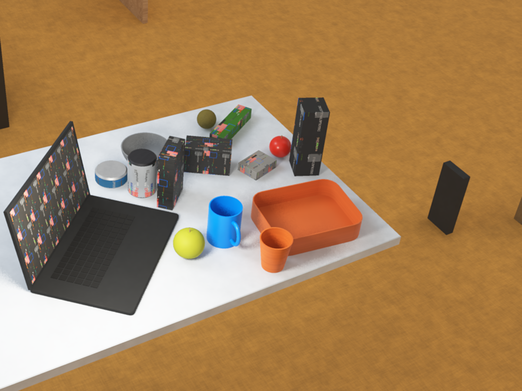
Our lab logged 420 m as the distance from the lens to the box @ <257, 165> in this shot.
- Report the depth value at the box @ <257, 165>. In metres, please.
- I think there's been a mix-up: it looks like 2.3 m, not 420 m.
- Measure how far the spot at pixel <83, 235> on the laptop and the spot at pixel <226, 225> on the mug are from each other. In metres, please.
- 0.35 m
